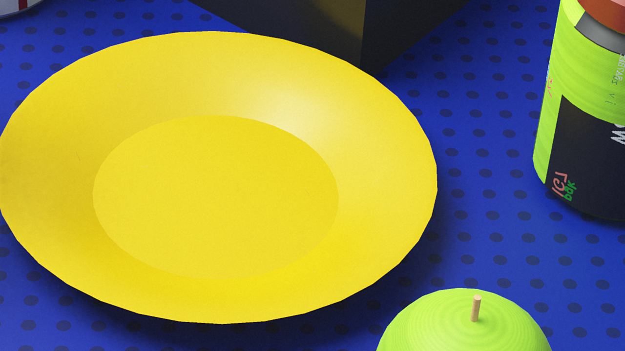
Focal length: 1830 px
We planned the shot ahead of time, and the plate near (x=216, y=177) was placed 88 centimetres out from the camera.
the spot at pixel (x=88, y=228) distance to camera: 84.3 centimetres
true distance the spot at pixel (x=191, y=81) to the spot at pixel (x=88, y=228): 11.4 centimetres
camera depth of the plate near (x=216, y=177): 88 centimetres
